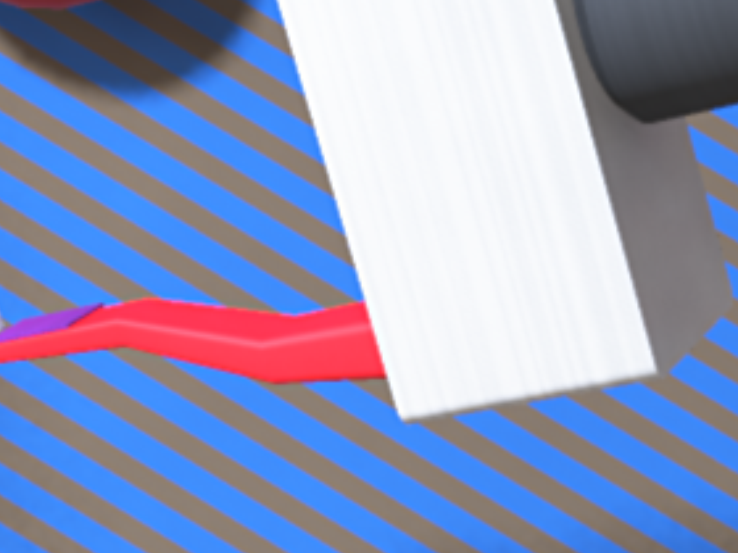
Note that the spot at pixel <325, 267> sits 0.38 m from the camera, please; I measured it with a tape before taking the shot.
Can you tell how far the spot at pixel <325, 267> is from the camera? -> 0.38 m
